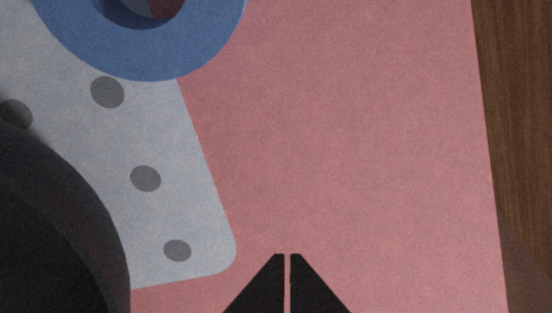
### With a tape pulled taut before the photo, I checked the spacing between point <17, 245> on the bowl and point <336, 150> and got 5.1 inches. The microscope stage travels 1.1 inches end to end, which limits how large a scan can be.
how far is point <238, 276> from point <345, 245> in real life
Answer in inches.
about 1.8 inches

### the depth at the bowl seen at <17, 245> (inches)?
about 6.7 inches

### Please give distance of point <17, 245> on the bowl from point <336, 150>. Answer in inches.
5.1 inches

